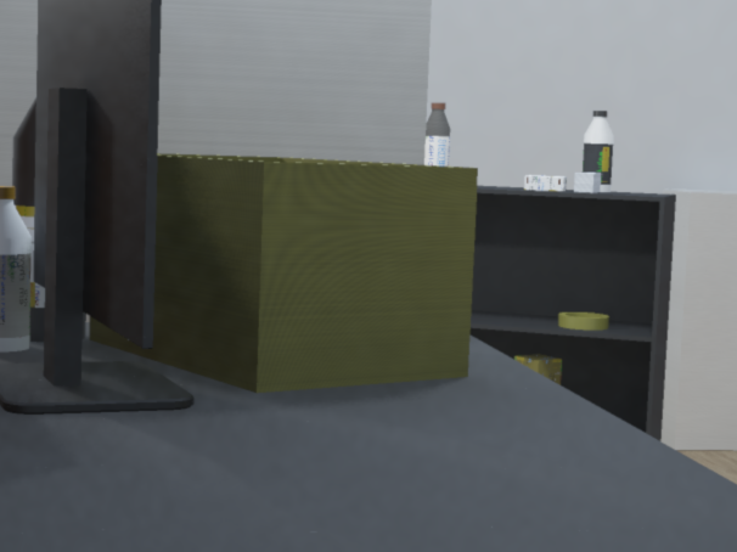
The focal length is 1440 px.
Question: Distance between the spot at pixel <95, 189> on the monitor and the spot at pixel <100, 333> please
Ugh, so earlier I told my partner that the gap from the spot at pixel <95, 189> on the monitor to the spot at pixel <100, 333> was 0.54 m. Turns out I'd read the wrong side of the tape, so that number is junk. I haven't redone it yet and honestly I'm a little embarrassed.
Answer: 0.42 m

